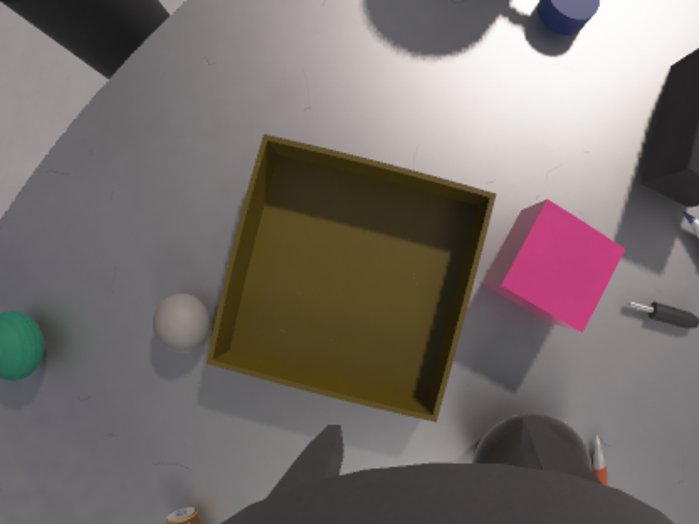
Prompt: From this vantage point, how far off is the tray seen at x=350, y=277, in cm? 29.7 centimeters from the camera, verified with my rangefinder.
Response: 29.7 centimeters

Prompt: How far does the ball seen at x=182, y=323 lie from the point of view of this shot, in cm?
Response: 27.3 centimeters

